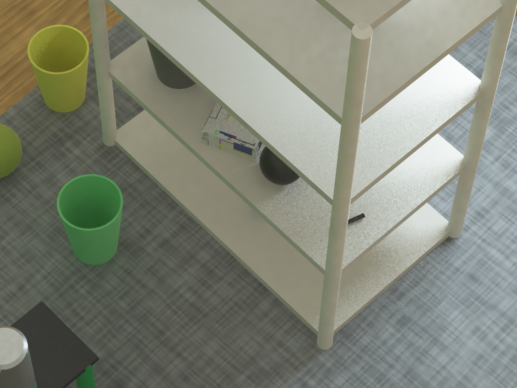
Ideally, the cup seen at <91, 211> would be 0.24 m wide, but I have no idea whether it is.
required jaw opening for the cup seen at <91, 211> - 0.08 m
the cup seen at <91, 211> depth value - 2.19 m
